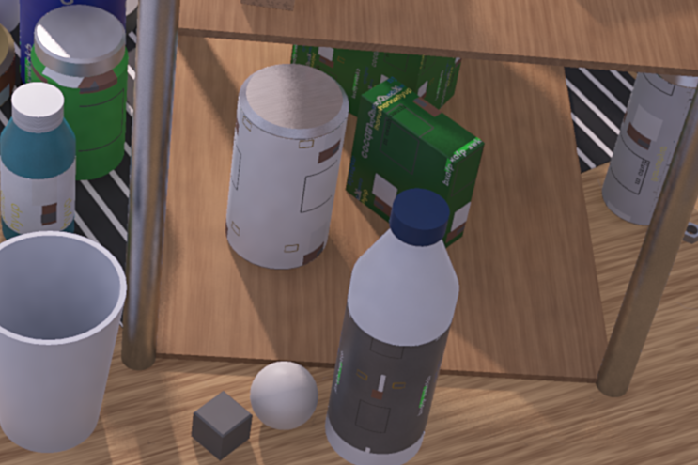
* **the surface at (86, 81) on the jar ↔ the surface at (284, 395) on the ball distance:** 0.24 meters
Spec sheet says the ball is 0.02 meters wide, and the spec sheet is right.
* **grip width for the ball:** 0.02 meters
